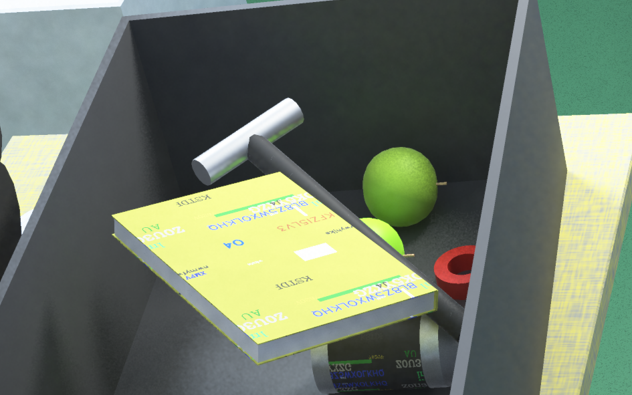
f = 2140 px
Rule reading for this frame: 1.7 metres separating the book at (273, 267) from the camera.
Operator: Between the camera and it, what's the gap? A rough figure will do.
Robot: 1.7 metres.
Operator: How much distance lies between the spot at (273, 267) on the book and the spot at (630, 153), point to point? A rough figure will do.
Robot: 0.5 metres.
